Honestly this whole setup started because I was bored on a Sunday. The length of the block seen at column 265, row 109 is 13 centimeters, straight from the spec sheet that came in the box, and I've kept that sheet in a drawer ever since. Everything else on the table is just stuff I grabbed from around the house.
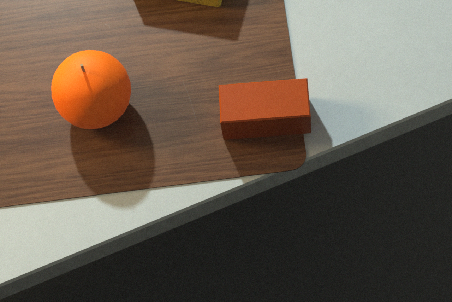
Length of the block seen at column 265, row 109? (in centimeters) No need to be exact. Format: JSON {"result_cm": 13}
